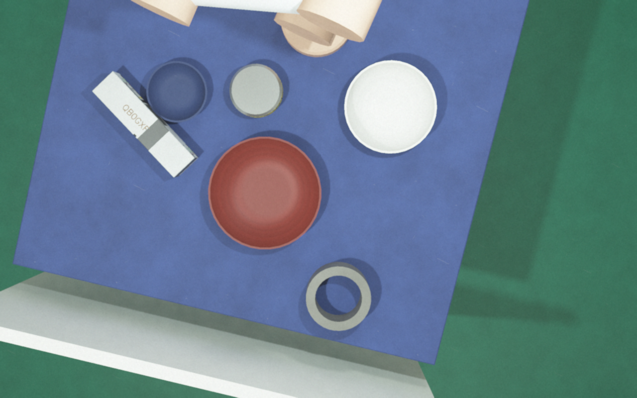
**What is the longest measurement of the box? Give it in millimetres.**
About 192 millimeters.

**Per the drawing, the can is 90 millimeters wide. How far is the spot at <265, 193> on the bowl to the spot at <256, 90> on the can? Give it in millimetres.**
About 181 millimeters.

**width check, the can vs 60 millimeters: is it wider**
Yep.

